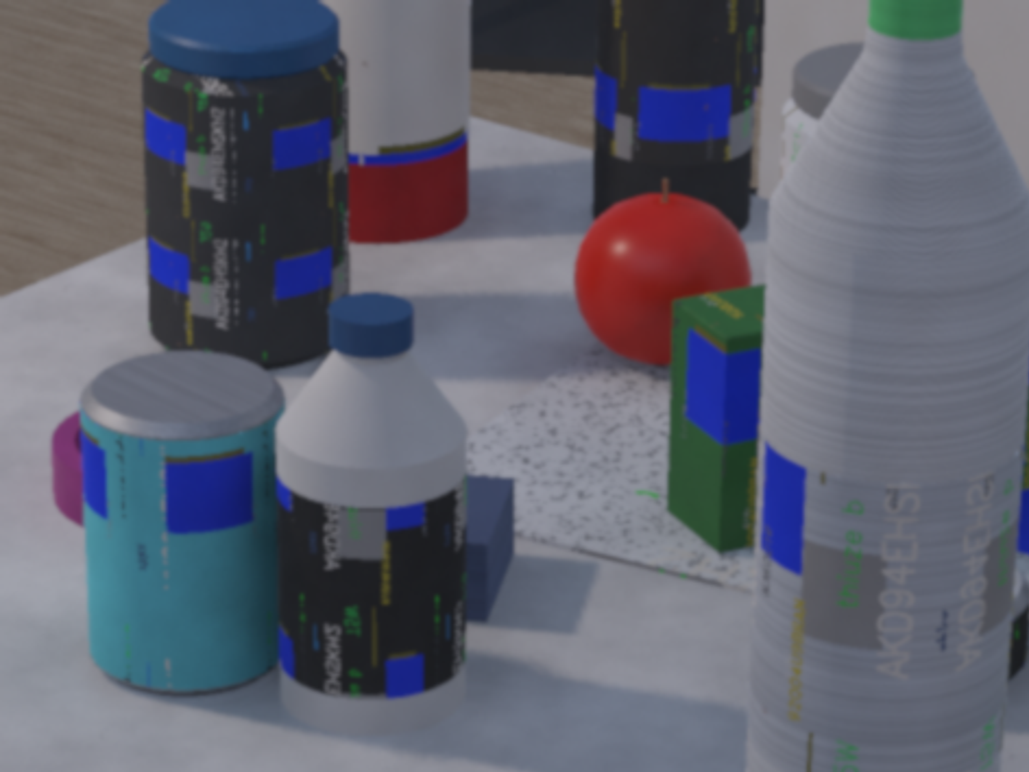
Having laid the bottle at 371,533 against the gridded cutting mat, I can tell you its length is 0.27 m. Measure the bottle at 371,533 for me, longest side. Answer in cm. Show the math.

Real span: about 27.0 cm (from the question)
There's nothing to calculate: the length is 27.0 cm.
